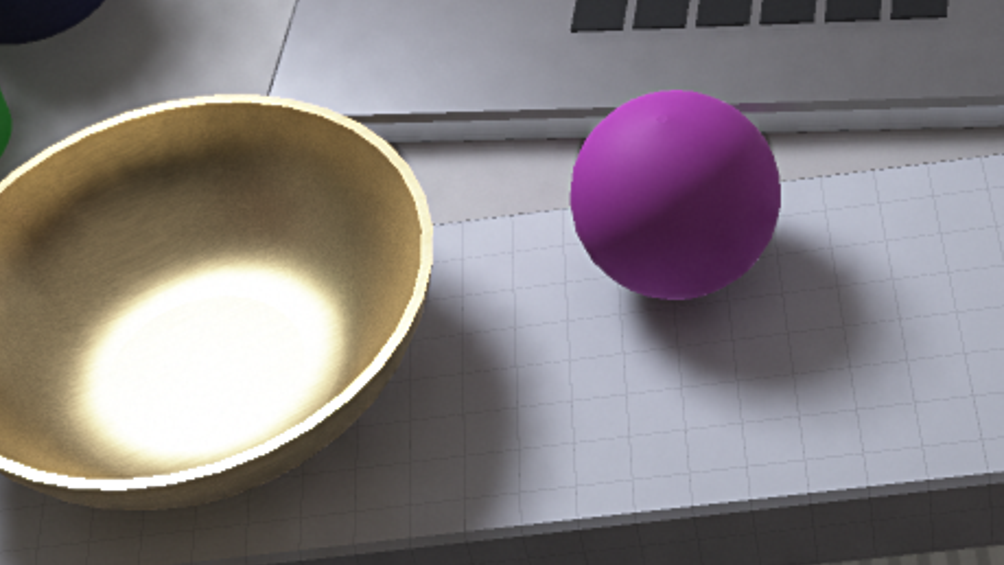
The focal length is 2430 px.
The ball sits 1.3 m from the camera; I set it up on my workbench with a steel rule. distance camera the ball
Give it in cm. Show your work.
Depth ≈ 130.0 cm, as given
There's nothing to calculate: the depth is 130.0 cm.
